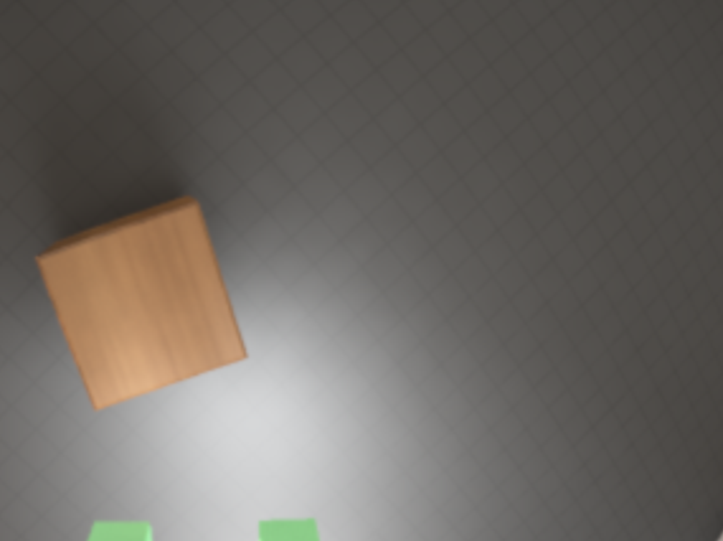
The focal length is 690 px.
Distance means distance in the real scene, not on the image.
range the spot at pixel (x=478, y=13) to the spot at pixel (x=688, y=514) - 30 centimetres
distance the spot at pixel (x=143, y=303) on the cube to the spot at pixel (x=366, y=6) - 15 centimetres
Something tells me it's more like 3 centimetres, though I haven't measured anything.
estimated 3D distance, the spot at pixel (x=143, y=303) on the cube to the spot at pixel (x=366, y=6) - 15 centimetres
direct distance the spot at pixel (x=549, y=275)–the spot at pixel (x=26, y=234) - 22 centimetres
